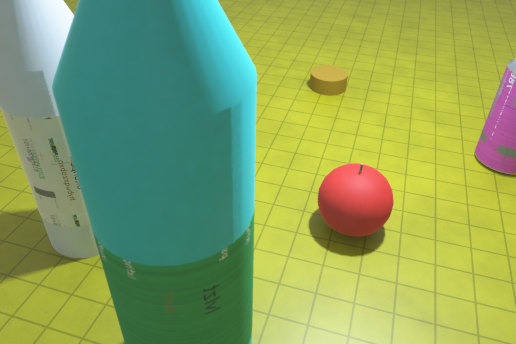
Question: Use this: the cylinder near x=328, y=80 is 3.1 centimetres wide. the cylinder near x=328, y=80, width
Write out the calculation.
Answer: True span ≈ 3.1 cm (your figure)
So the width is 3.1 cm.
